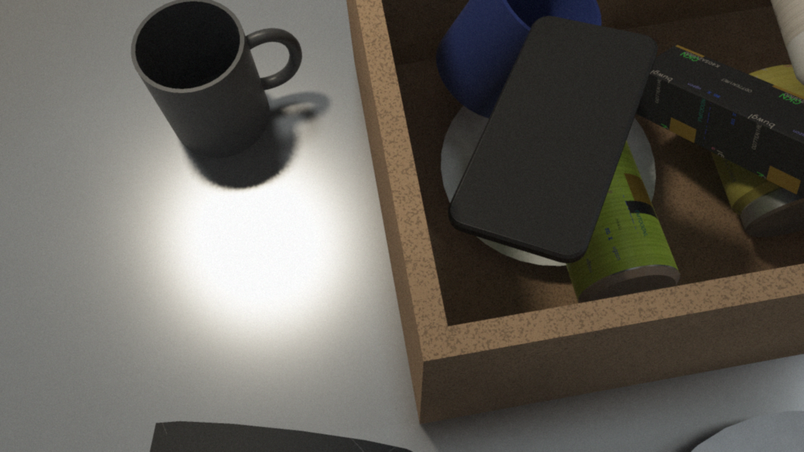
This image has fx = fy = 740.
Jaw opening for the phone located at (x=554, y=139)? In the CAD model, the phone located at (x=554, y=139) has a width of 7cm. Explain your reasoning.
Real span ≈ 7.0 cm (your figure)
No estimate is needed, so the answer is 7.0 cm.
